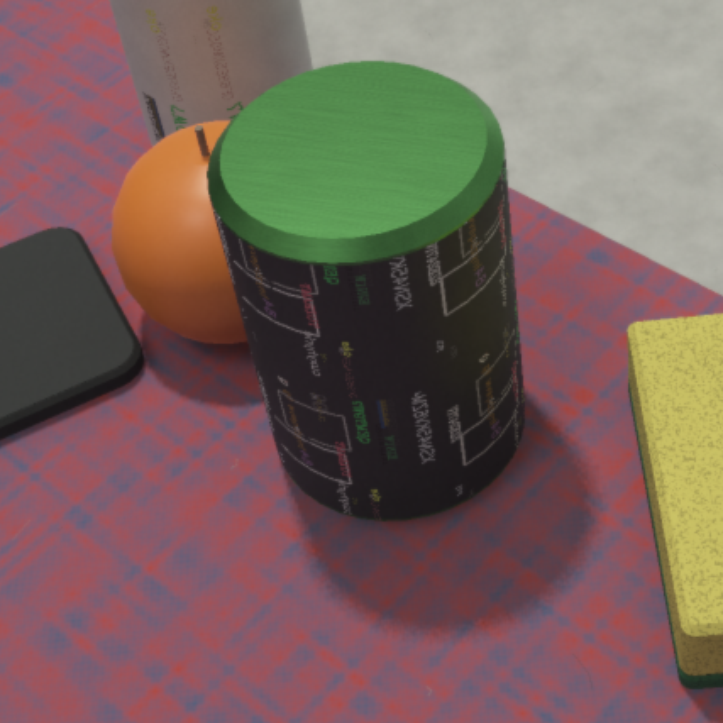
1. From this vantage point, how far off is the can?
0.362 m or so.
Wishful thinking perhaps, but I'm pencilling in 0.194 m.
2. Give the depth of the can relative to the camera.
0.362 m, roughly.
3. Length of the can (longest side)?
Roughly 0.126 m.
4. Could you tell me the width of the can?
Around 0.07 m across.
